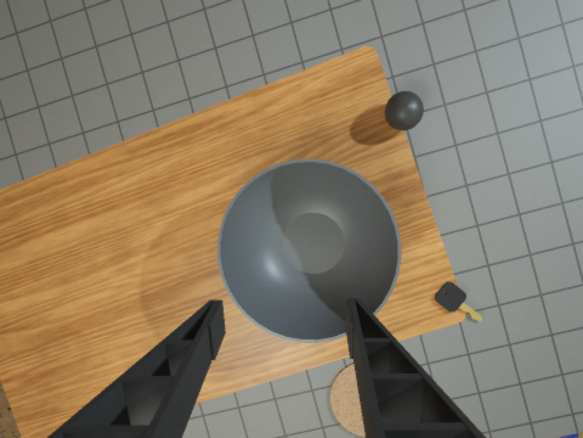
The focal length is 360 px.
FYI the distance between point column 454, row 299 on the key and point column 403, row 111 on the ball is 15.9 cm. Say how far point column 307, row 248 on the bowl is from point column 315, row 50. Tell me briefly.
16.7 cm
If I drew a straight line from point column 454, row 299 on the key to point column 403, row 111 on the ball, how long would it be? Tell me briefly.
From what you told me, 15.9 cm.
